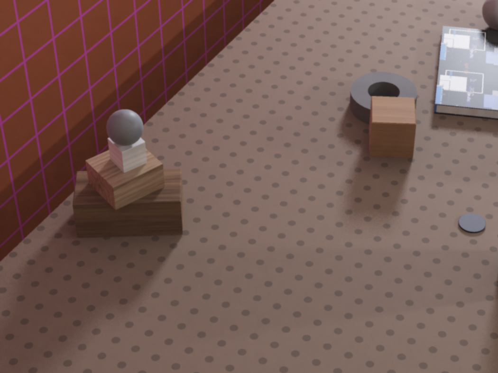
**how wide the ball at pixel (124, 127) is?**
3 cm

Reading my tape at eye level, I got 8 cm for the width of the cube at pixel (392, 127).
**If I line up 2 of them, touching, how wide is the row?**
16 cm

